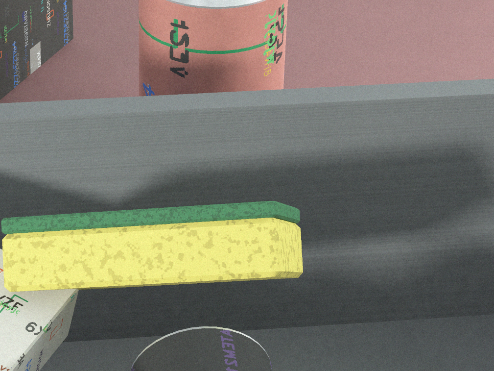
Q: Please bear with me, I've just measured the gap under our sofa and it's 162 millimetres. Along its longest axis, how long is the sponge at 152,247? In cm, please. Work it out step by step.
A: Depth: about 67.4 cm
Endpoints: (3, 254), (300, 238)
Apparent size = sqrt((300 - 3)^2 + (254 - 238)^2) = 297 px
Focal length: about 1780 px
Real size = depth * apparent size / focal length = 67.4 * 297 / 1780 = 11.2 cm
